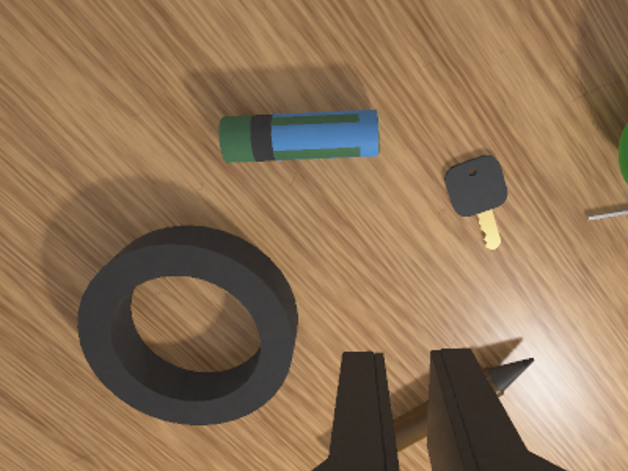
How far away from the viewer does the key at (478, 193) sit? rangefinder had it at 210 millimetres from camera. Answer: 210 millimetres
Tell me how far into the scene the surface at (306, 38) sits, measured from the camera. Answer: approximately 193 millimetres
